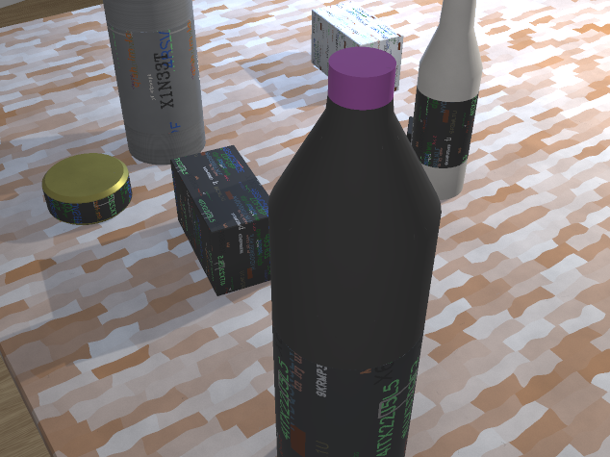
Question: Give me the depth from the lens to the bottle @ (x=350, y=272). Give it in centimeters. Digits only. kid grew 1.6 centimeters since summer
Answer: 34.8

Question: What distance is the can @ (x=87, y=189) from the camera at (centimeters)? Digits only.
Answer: 72.2

